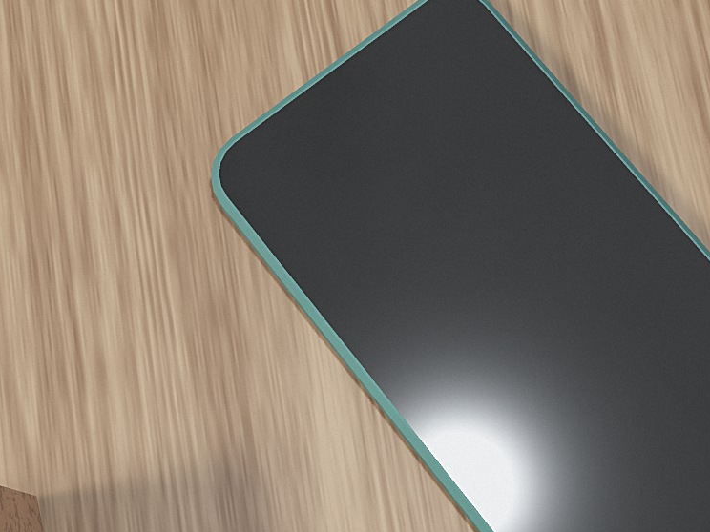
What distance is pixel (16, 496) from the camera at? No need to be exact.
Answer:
~28 cm
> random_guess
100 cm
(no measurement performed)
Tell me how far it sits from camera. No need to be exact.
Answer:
~28 cm
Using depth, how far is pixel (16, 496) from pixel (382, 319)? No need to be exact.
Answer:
~8 cm
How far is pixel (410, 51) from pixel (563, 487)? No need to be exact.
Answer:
~10 cm
